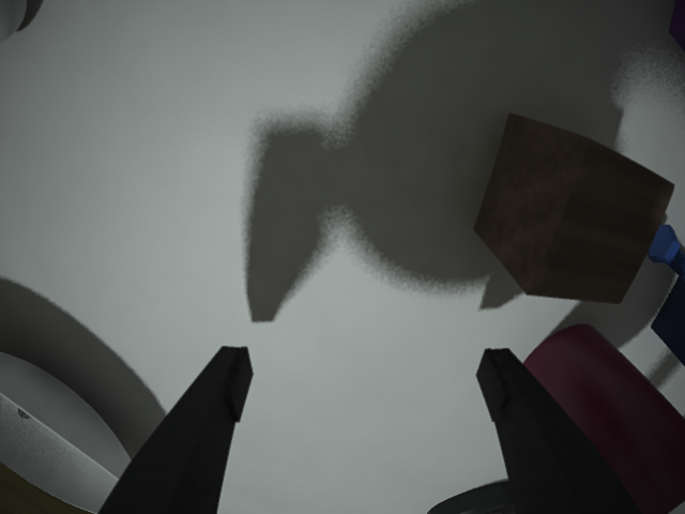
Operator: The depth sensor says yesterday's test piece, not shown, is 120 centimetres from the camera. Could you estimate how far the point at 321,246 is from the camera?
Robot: around 10.6 centimetres
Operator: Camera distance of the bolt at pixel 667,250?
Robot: around 9.8 centimetres
